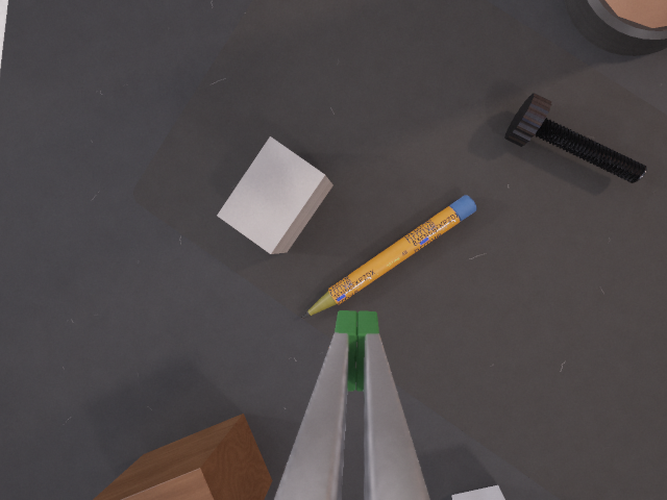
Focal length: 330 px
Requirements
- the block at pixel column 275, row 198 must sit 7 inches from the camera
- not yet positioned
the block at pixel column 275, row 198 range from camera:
8 inches
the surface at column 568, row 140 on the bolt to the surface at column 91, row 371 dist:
14 inches
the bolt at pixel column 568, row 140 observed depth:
7 inches
